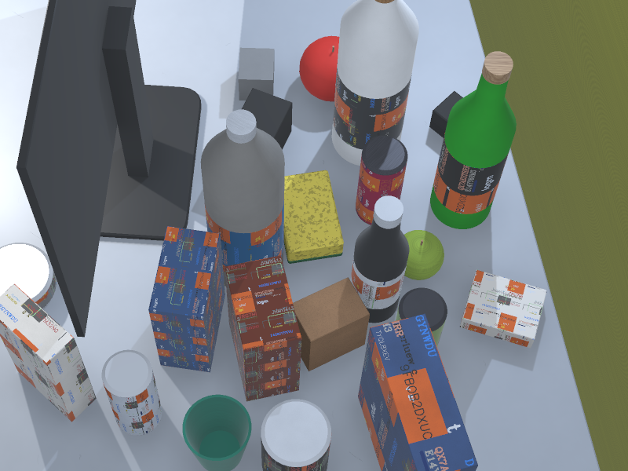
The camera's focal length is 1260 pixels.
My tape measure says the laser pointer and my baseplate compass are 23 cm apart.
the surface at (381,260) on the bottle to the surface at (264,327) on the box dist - 15 cm
